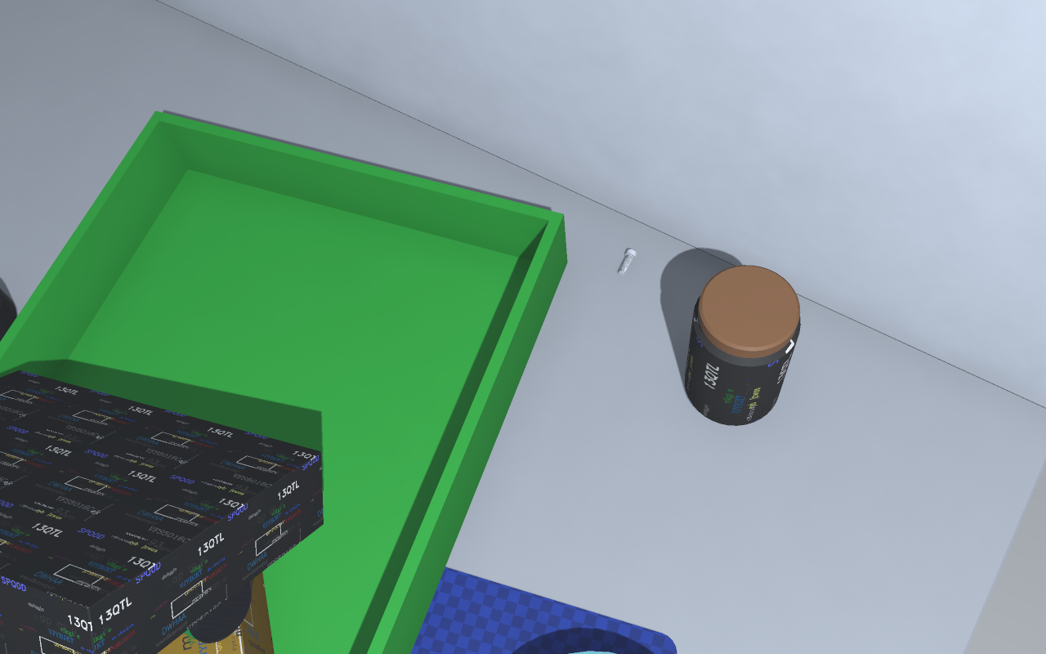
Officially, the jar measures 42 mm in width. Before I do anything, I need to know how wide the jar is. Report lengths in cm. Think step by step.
Physical span ≈ 4.2 cm (from the question)
There's nothing to calculate: the width is 4.2 cm.
